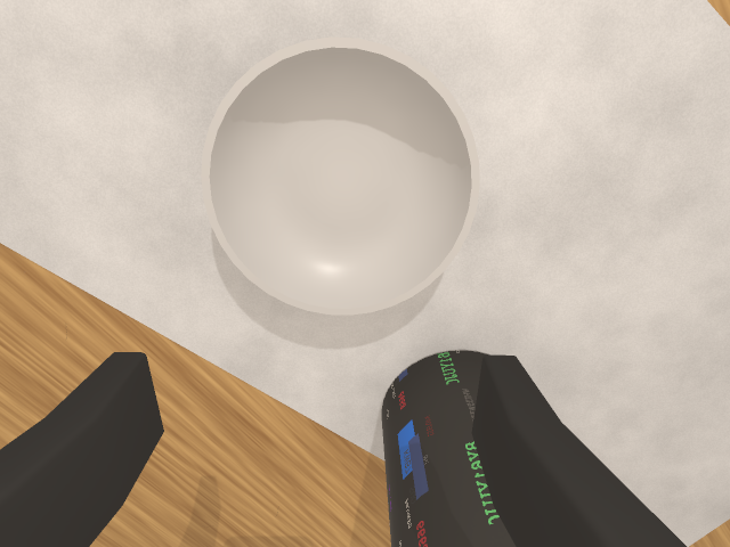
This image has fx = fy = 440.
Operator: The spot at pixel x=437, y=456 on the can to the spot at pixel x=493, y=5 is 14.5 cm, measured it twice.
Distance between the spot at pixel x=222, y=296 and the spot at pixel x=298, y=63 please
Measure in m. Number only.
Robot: 0.094
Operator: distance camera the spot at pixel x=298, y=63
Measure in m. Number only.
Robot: 0.132
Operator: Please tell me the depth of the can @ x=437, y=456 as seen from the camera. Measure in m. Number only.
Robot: 0.14
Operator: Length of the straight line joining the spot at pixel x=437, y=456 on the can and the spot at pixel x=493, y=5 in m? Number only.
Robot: 0.145
